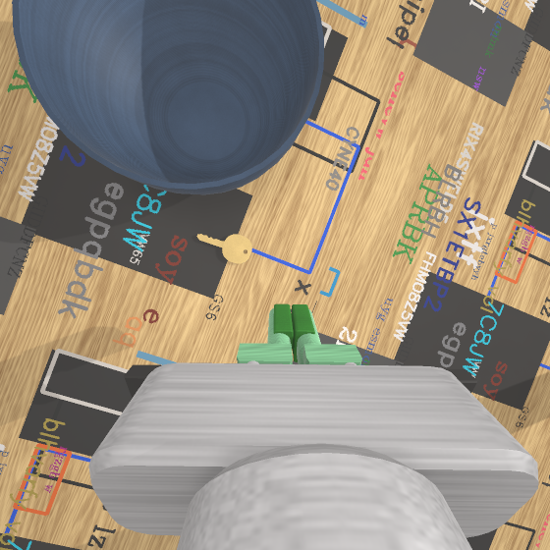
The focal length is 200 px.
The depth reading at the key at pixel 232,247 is 18 cm.
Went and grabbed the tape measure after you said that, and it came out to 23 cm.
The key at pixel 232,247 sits 23 cm from the camera.
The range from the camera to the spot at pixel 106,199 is 22 cm.
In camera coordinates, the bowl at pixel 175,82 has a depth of 21 cm.
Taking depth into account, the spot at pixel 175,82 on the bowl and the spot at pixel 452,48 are 33 cm apart.
